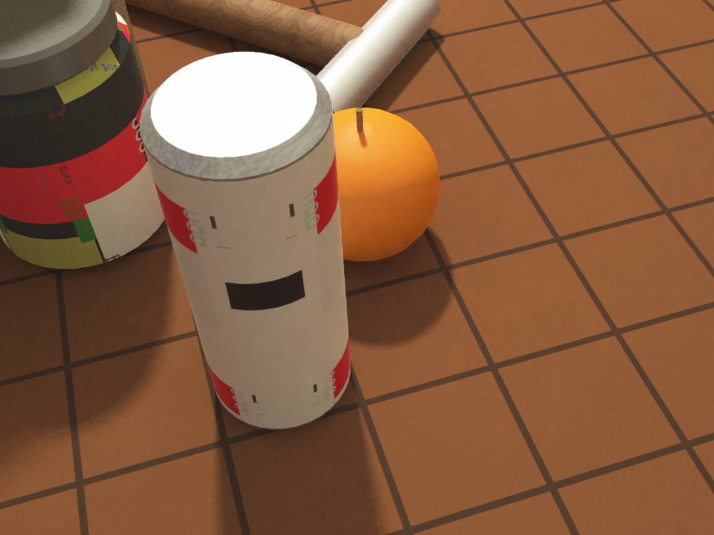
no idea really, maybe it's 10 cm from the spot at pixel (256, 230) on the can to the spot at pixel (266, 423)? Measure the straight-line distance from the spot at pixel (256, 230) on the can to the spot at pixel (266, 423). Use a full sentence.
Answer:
Going straight from the spot at pixel (256, 230) on the can to the spot at pixel (266, 423) covers 10.2 cm.
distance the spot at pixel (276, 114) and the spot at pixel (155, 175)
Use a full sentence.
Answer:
From the spot at pixel (276, 114) to the spot at pixel (155, 175) it is 3.7 cm.
